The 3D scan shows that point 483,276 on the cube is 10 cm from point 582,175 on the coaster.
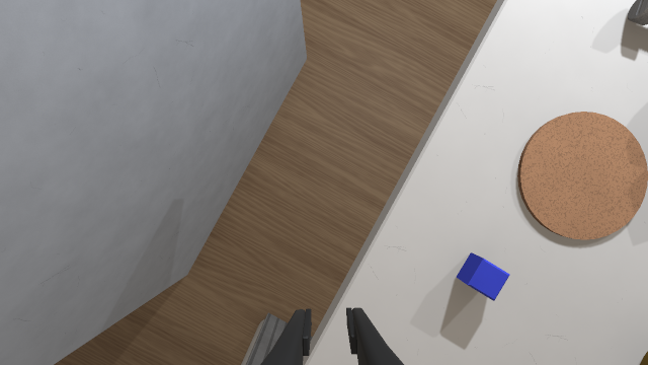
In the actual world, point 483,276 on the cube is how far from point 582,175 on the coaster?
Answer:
10 cm
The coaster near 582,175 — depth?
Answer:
about 22 cm
